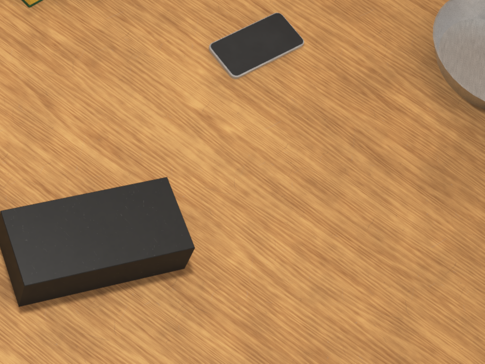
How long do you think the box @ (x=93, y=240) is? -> ~25 centimeters
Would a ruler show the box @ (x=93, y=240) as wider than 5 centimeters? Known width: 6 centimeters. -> yes
